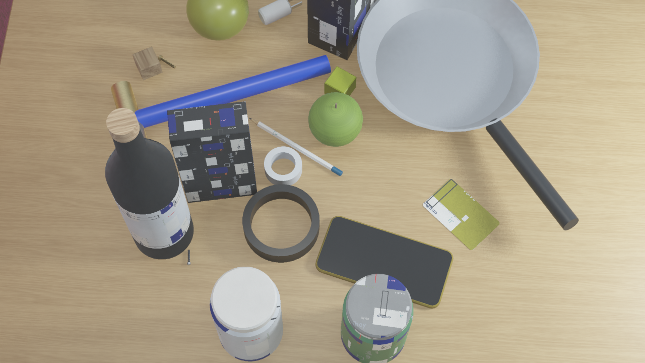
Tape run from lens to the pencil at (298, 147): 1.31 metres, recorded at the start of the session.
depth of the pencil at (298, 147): 1.31 metres
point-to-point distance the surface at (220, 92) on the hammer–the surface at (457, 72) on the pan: 0.32 metres
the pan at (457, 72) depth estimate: 1.36 metres
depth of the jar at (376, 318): 1.1 metres
